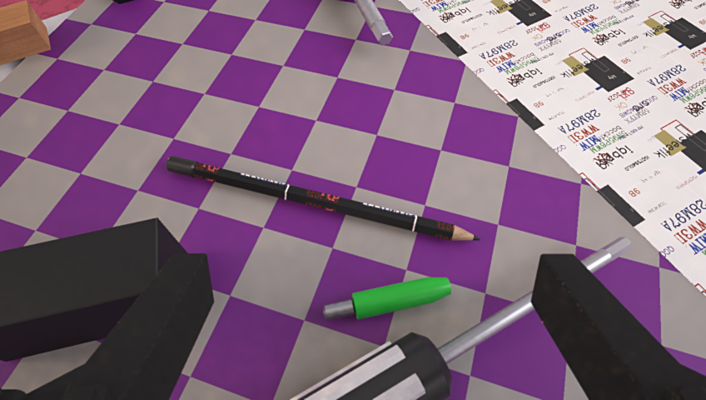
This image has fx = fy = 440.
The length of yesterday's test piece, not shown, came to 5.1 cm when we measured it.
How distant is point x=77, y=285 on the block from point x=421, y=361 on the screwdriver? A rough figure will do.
11 cm
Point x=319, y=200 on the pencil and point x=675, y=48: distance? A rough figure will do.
20 cm
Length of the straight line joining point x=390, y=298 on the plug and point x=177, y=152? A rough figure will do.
12 cm
